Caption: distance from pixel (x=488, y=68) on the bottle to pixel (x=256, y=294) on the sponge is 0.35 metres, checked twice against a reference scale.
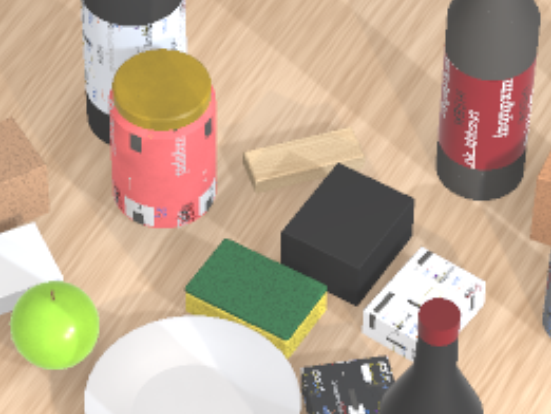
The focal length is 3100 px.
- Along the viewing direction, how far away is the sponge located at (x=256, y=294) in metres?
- 3.36 metres
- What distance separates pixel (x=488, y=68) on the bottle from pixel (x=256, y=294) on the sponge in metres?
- 0.35 metres
